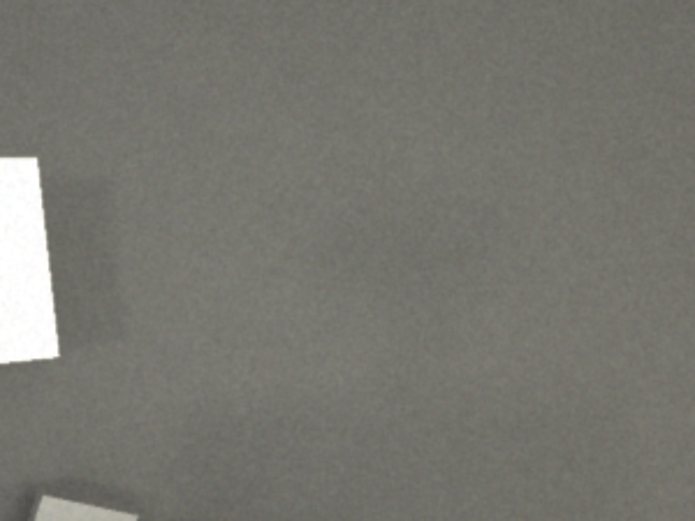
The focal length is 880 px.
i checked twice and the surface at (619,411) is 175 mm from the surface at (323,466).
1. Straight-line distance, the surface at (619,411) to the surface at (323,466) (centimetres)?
That's given as 17.5 cm.
